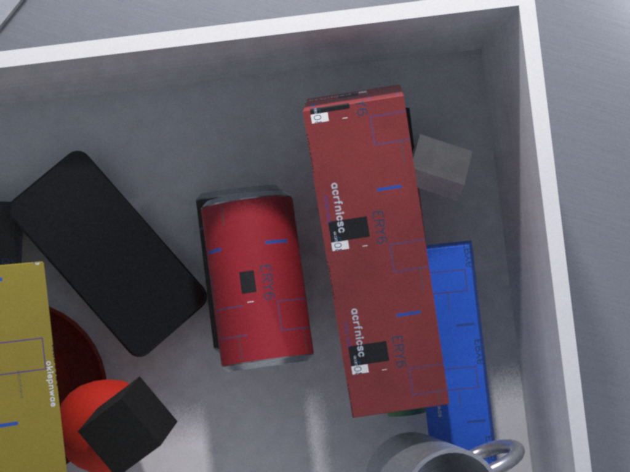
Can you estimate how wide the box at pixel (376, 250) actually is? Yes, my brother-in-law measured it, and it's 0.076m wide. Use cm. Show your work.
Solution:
True span = 7.6 cm (given)
There's nothing to calculate: the width is 7.6 cm.
